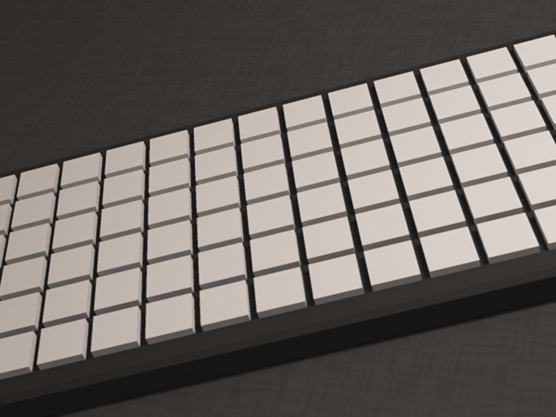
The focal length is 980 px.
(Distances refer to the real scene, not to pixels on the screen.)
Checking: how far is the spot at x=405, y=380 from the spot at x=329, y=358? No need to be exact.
Estimated: 3 centimeters.
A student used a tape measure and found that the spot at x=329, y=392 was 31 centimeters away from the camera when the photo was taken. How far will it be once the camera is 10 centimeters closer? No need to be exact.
That would be 21 centimeters.
